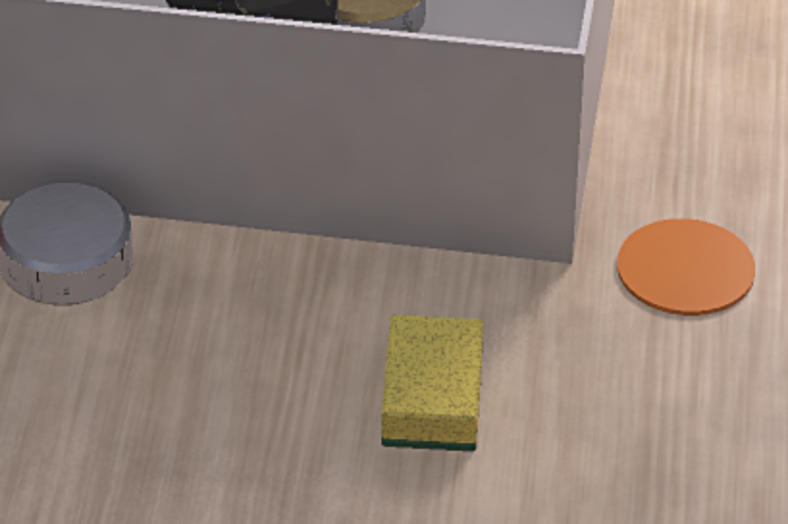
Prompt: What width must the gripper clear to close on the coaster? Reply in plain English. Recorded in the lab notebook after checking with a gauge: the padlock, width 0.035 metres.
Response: roughly 0.09 metres

